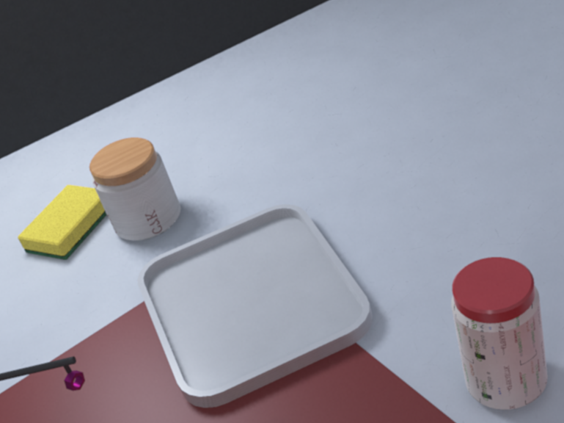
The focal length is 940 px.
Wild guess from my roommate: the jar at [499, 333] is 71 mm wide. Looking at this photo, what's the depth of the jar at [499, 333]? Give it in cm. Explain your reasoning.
Actual span ≈ 6.9 cm
Opposite edges: (457, 340), (542, 326)
Apparent span = √((542 − 457)² + (340 − 326)²) = 86 px
Depth = focal length × actual span ÷ apparent span = 940 × 6.9 ÷ 86 = 75.4 cm
